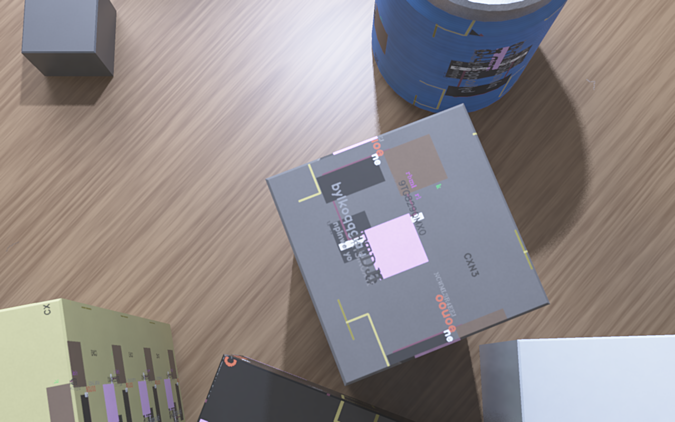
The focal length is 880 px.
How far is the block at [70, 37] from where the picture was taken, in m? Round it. 0.45 m
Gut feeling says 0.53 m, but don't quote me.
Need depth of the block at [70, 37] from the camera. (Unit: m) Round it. 0.45 m
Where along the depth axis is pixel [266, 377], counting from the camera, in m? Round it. 0.38 m
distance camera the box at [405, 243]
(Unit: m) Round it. 0.28 m
